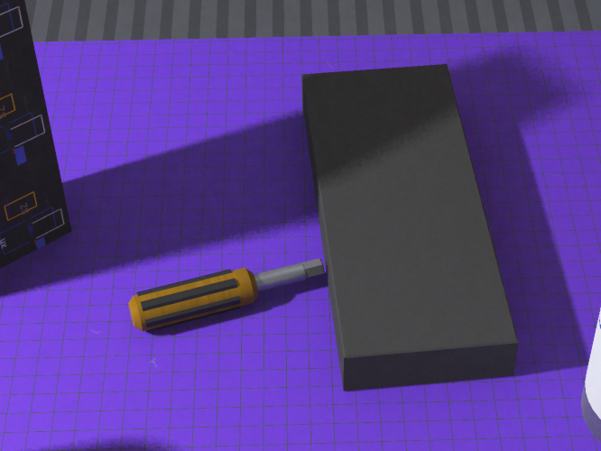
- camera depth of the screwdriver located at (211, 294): 66.4 cm
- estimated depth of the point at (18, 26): 61.7 cm
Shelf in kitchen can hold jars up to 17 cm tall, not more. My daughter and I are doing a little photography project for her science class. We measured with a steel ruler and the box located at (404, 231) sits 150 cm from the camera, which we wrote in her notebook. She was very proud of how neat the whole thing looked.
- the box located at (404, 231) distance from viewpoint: 150 cm
